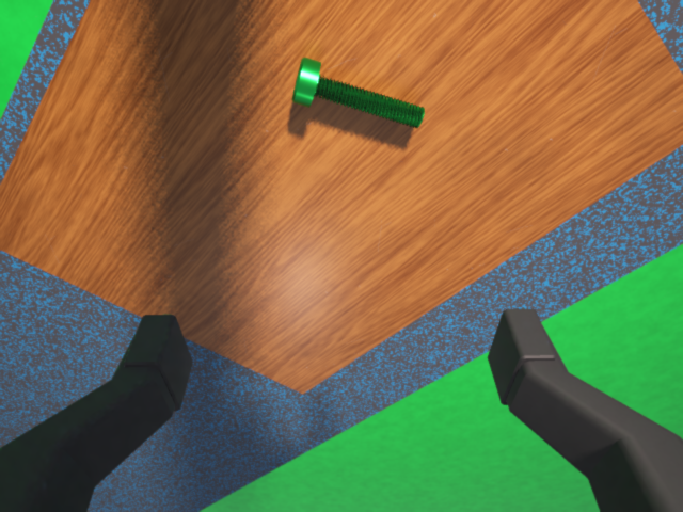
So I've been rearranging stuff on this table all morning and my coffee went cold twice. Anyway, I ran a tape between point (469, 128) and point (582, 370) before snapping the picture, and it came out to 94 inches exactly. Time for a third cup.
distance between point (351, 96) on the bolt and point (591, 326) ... 86.1 inches.
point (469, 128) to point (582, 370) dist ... 94 inches.
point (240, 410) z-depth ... 27.9 inches.
